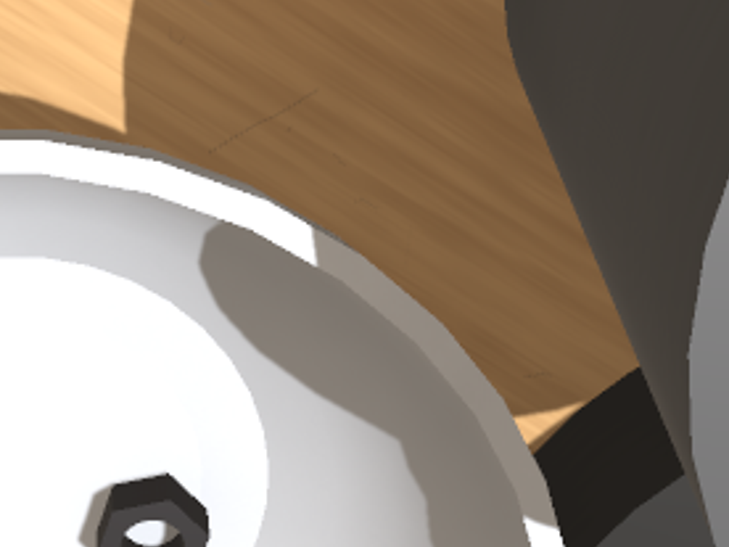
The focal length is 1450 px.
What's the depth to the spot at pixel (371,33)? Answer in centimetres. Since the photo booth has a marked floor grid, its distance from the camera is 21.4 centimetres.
21.4 centimetres

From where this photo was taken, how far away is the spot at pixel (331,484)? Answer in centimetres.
22.6 centimetres

